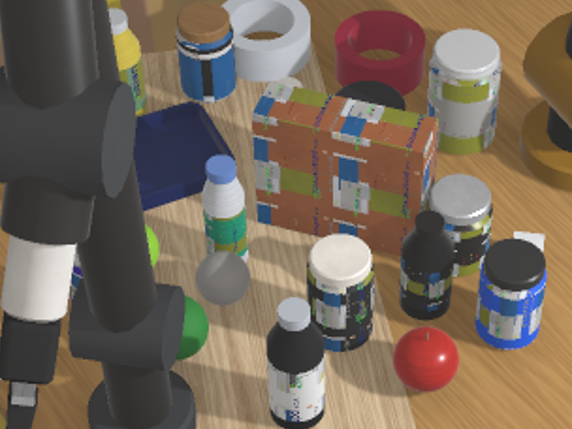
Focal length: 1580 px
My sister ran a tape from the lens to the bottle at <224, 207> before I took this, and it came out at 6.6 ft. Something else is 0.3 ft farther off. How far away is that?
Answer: 6.9 ft
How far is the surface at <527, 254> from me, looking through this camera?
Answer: around 6.3 ft
